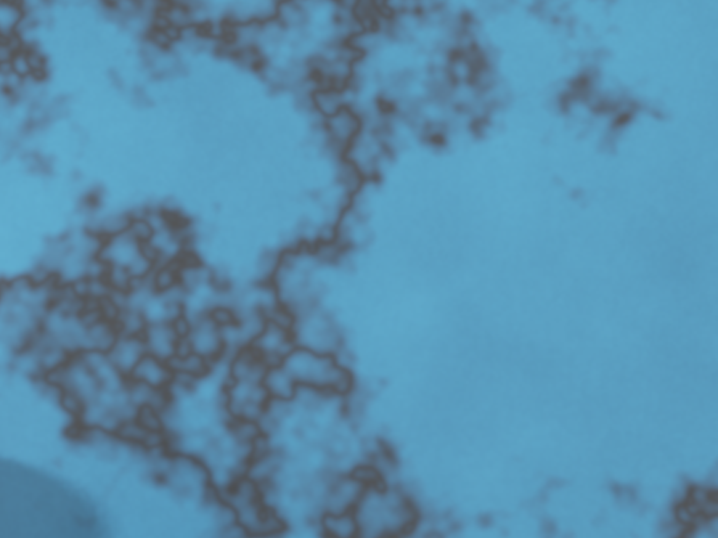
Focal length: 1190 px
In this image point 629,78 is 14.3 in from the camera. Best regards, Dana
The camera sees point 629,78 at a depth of 14.3 in.
